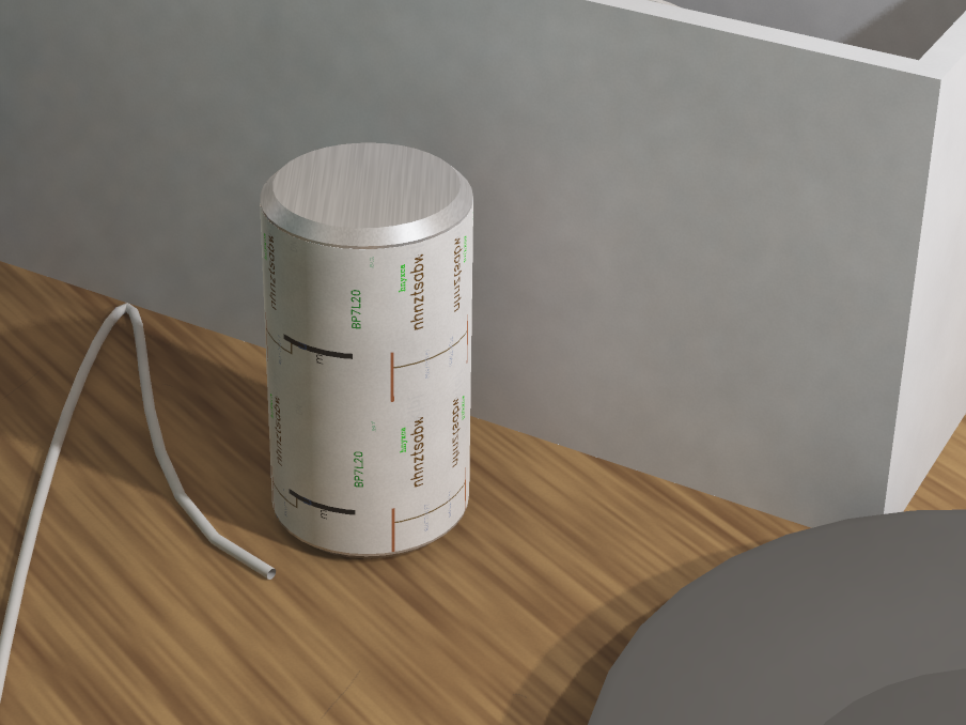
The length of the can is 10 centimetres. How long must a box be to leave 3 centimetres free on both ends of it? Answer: That would be 16 centimetres.
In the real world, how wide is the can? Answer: The width of the can is 4.8 centimetres.
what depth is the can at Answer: The distance from the camera to the can is 45.5 centimetres.
